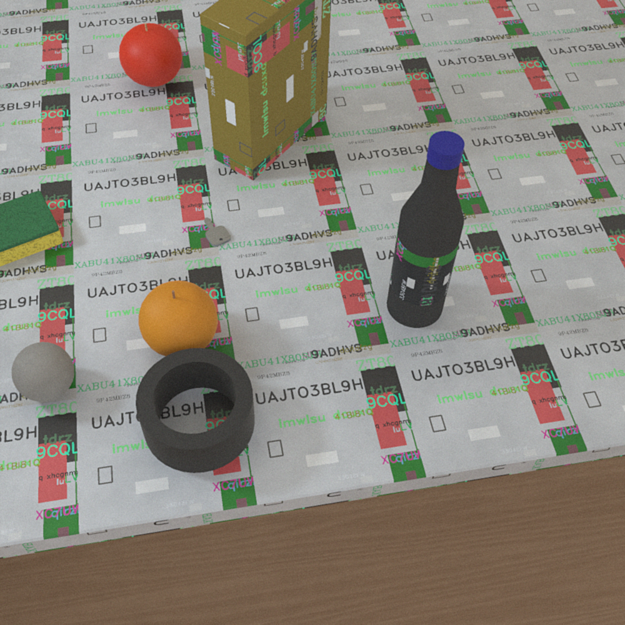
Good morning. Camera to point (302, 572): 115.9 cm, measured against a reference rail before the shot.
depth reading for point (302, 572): 115.9 cm
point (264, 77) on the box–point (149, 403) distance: 27.6 cm
